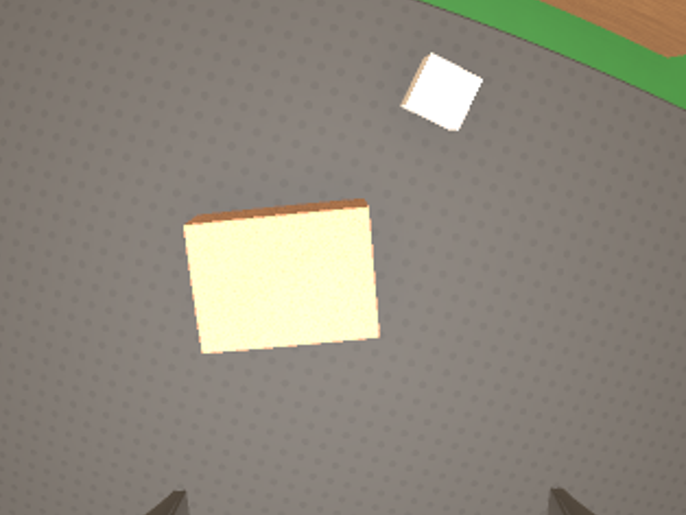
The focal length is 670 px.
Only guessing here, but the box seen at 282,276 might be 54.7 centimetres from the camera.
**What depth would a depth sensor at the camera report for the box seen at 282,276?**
Roughly 44.2 centimetres.

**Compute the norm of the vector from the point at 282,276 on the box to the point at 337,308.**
Roughly 4.3 centimetres.

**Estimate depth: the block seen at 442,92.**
Roughly 43.4 centimetres.

